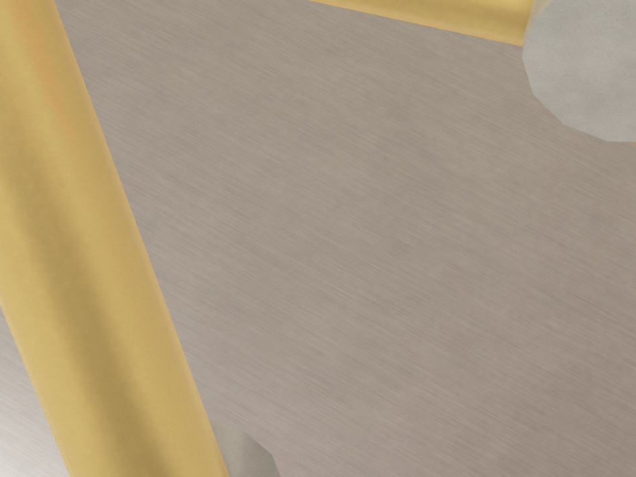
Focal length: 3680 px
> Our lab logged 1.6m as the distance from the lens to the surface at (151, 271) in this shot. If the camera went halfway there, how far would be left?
Going by the figure you gave, it's 0.8m.
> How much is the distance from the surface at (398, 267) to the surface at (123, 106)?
I get 0.21m.
